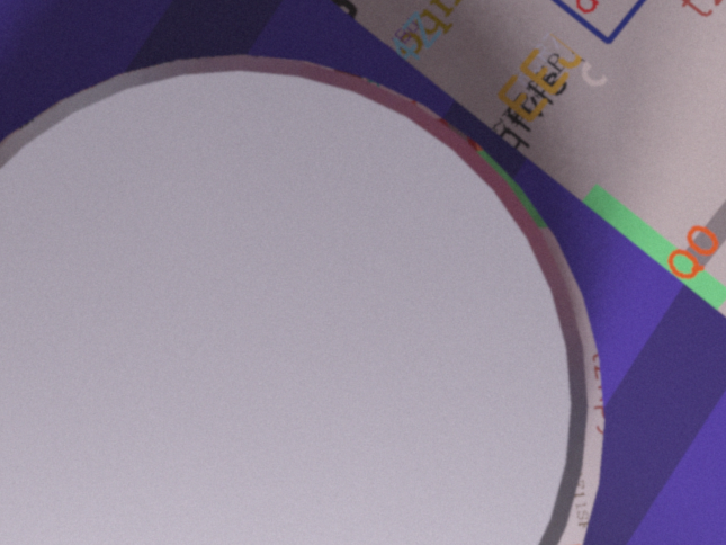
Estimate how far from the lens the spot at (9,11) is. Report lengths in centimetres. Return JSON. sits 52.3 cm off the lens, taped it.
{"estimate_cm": 52.3}

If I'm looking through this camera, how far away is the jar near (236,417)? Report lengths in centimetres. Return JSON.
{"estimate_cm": 40.5}

